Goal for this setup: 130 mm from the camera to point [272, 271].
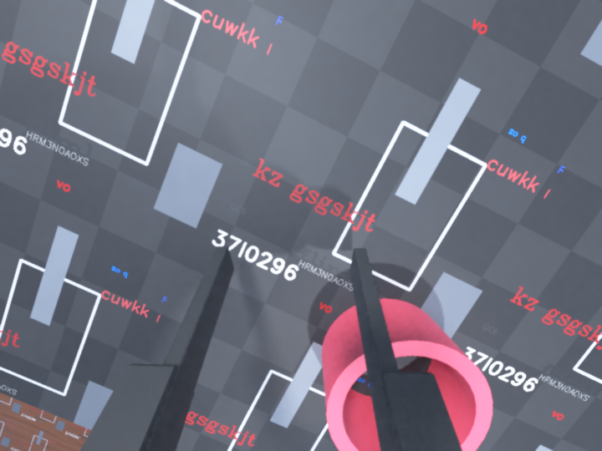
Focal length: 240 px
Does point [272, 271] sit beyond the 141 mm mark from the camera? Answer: yes
